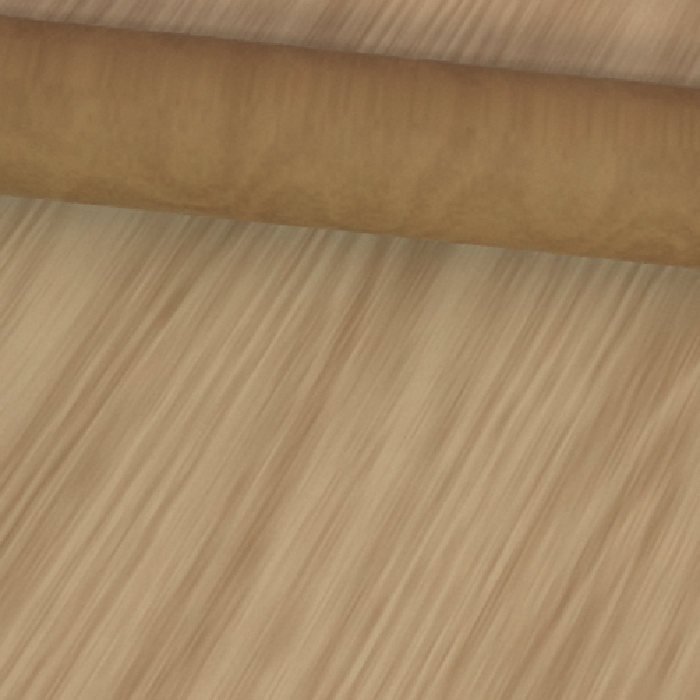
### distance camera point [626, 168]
About 10.4 inches

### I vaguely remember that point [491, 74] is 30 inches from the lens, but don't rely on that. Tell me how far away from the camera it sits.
About 10.6 inches

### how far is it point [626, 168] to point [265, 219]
About 2 inches

